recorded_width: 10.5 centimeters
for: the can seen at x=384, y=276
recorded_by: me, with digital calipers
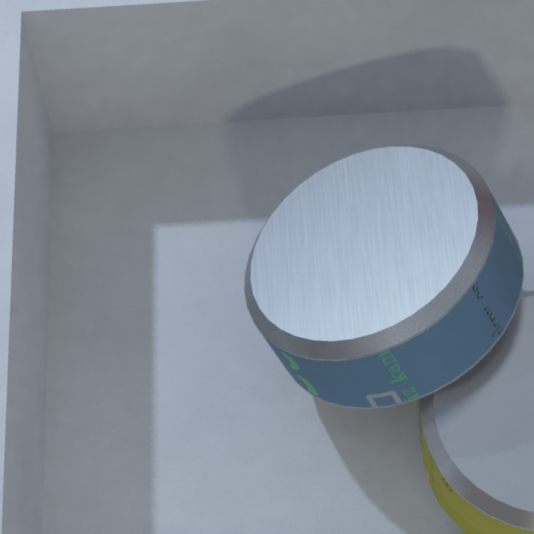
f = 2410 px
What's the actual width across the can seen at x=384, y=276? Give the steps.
Physical span = 10.5 cm, as given
No estimate is needed, so the answer is 10.5 cm.
